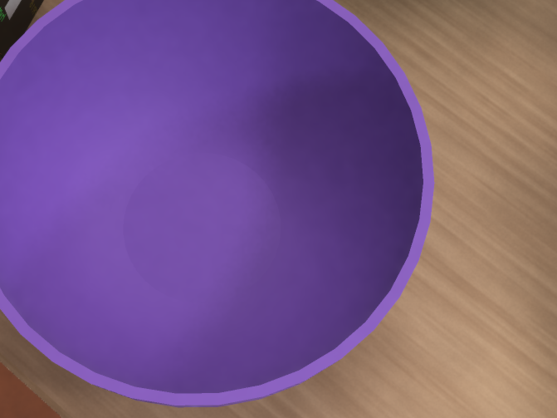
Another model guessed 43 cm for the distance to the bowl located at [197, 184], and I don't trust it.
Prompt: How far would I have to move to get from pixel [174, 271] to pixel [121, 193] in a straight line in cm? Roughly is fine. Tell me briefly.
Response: About 3 cm.

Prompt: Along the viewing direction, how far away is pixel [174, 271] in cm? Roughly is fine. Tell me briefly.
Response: It's 35 cm away.

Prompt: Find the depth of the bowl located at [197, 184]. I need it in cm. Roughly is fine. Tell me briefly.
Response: Depth: 36 cm.

